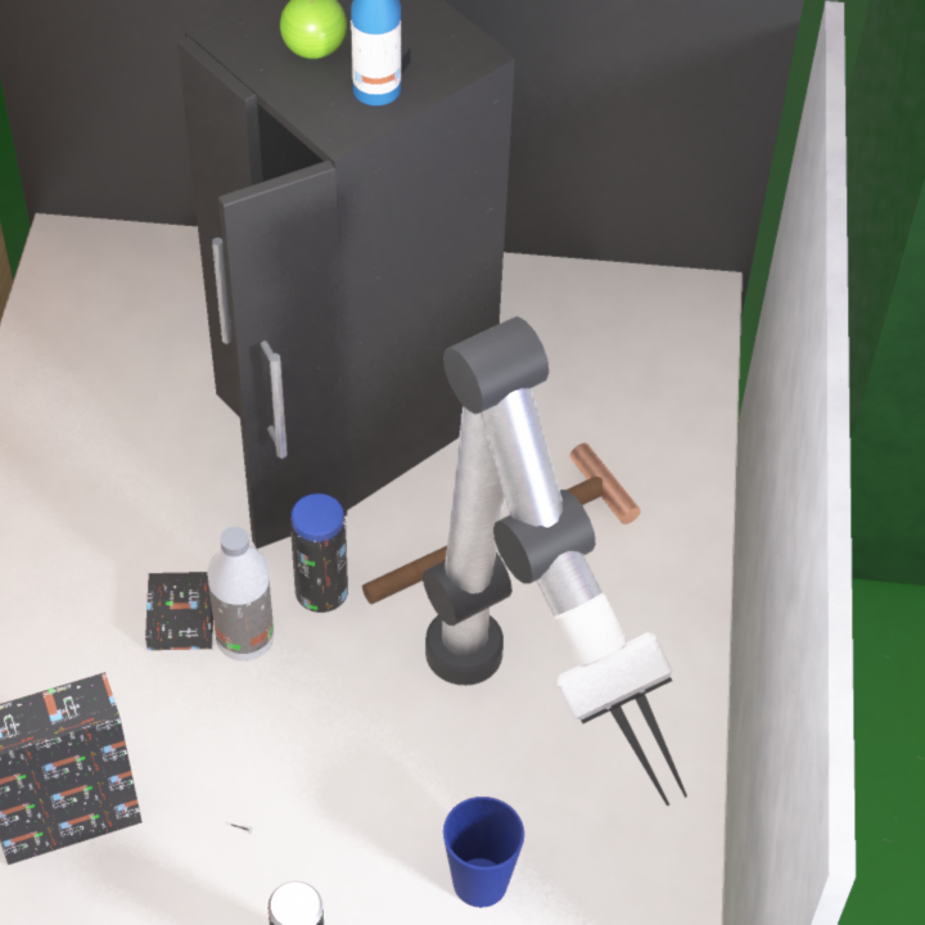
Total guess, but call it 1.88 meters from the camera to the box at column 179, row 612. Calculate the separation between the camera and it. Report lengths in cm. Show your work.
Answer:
Real size ≈ 7.2 cm
Opposite edges: (147, 610), (211, 610)
Size in pixels = 211 − 147 = 64 px
Focal length ≈ 2060 px
Depth = focal length × real size ÷ size in pixels = 2060 × 7.2 ÷ 64 = 231.8 cm
